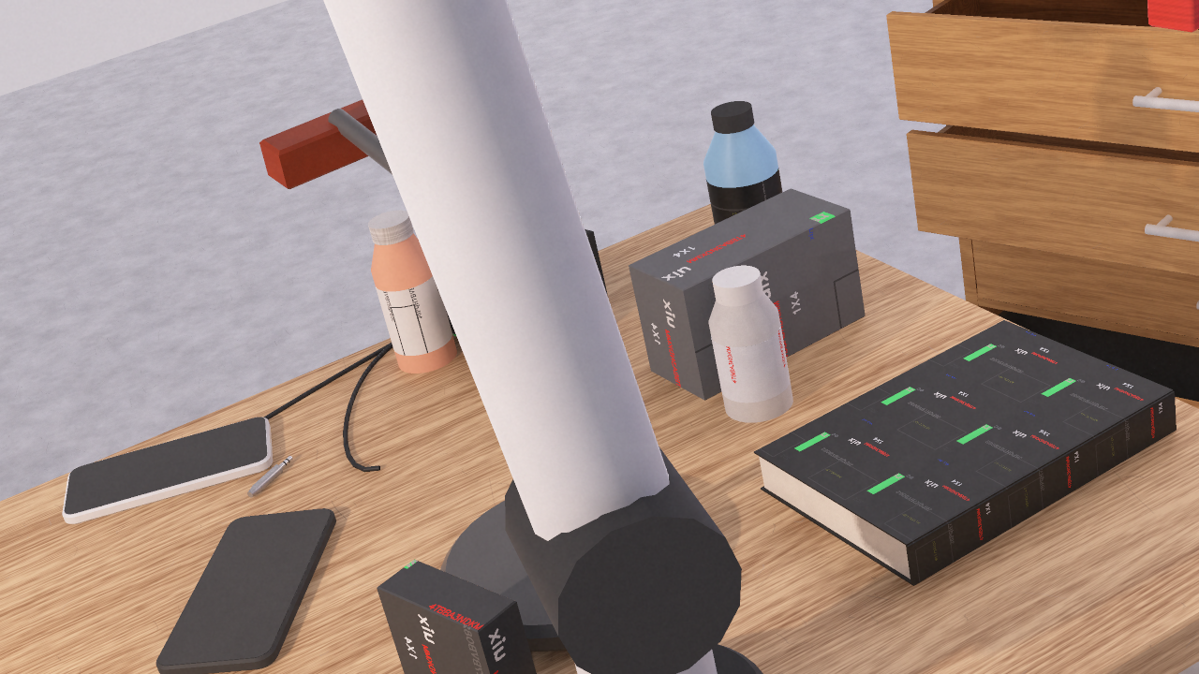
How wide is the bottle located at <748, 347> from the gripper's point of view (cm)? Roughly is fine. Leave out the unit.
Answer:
4
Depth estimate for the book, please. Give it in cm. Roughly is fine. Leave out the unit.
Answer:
94
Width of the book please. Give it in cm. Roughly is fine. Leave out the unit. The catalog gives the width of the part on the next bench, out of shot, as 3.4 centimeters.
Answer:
21
